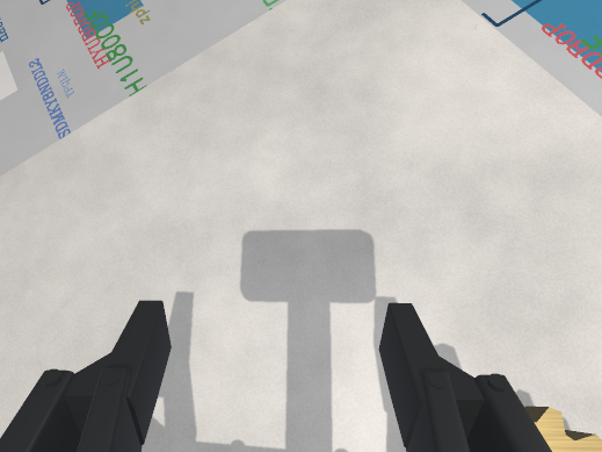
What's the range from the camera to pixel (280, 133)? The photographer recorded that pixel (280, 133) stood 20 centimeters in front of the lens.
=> 20 centimeters.
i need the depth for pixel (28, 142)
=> 22.1 centimeters.
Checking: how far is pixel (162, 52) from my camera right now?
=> 23 centimeters.
